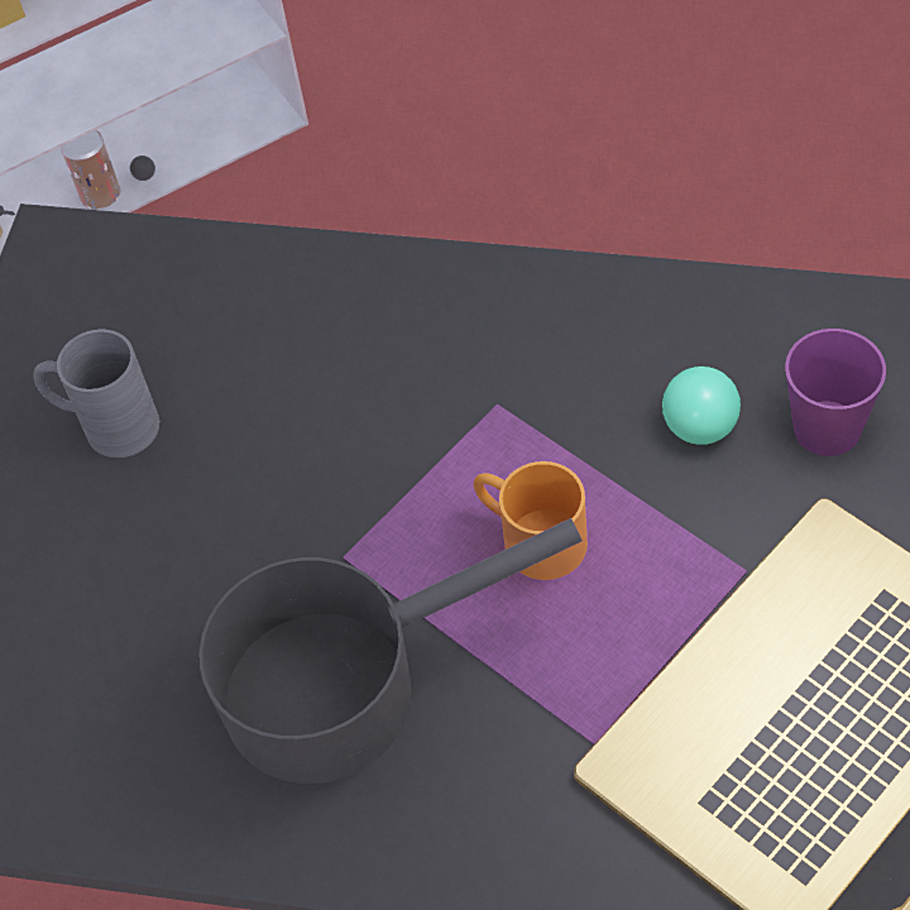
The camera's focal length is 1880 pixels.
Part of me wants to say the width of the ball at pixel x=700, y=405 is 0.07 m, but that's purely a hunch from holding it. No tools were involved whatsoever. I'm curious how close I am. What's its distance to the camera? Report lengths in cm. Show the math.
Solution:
Actual span ≈ 7.0 cm
Edges: (674, 432), (728, 378)
Span in the image = √((728 - 674)² + (432 - 378)²) = 76 px
Distance from the camera = focal length × actual span / span in the image = 1880 × 7.0 / 76 = 173.2 cm
